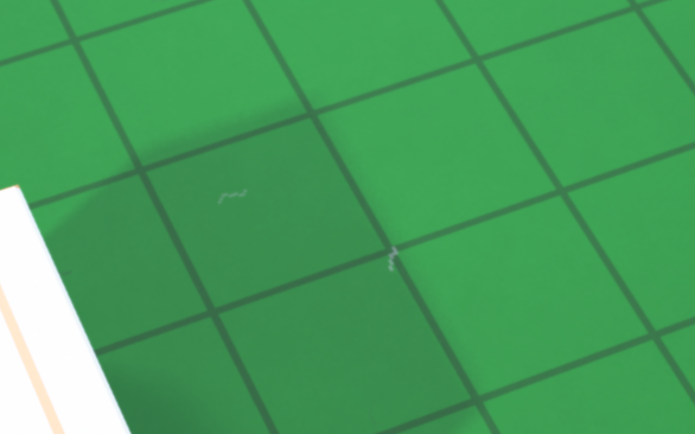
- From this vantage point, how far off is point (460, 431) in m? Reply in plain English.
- The camera is separated from point (460, 431) by 0.356 m.
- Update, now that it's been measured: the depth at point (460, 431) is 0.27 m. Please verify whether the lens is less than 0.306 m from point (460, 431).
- yes
